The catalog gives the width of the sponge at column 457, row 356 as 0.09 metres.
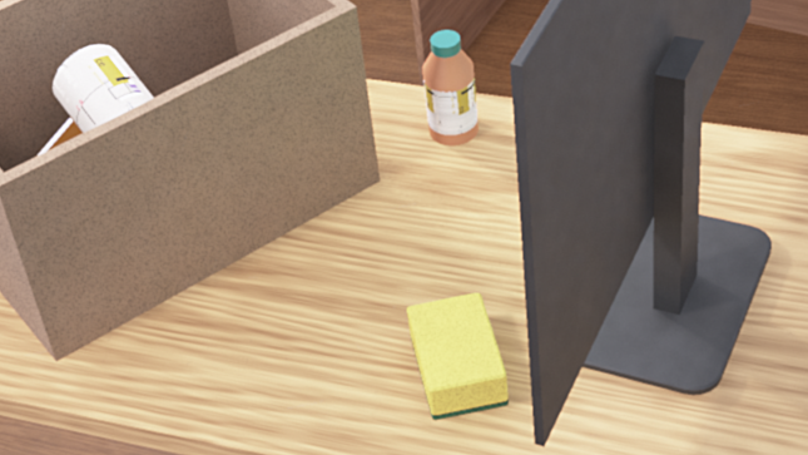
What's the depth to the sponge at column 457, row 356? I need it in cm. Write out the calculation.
Real size = 9.0 cm (from the question)
Edges: (419, 366), (497, 345)
Size in pixels = sqrt((497 - 419)**2 + (366 - 345)**2) = 81 px
Focal length ~ 1620 px
Distance = focal length * real size / size in pixels = 1620 * 9.0 / 81 = 180.0 cm
